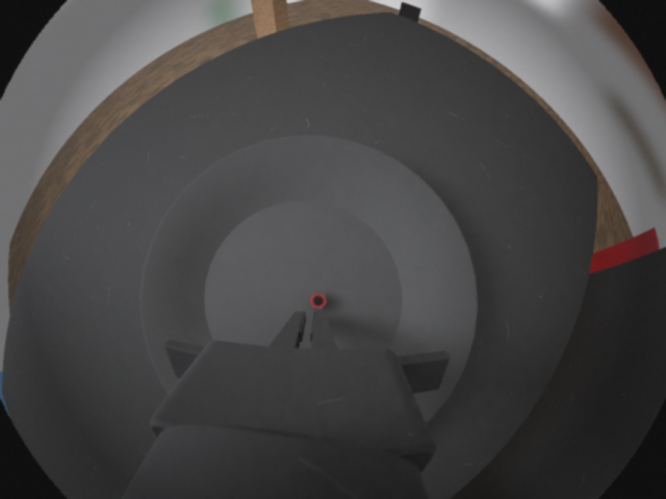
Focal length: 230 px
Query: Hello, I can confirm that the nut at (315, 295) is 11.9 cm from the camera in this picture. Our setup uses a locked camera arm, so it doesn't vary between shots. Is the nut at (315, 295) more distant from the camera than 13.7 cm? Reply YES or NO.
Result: NO
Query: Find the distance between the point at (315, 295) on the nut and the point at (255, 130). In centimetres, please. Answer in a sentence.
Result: A straight line from the point at (315, 295) on the nut to the point at (255, 130) would be 13.9 cm long.
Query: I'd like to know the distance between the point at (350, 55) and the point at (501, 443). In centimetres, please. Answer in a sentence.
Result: The direct distance between the point at (350, 55) and the point at (501, 443) works out to 41.5 cm.
